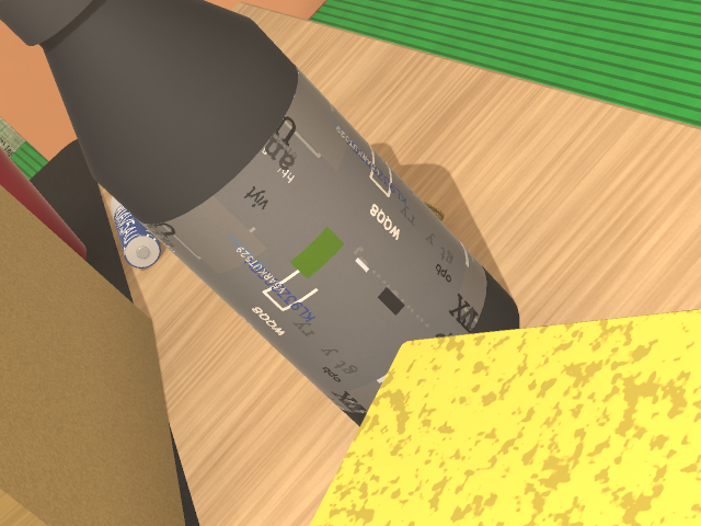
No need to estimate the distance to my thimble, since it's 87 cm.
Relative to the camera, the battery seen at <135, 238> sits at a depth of 59 cm.
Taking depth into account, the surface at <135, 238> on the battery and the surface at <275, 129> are 24 cm apart.
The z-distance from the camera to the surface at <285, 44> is 66 cm.
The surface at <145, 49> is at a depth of 35 cm.
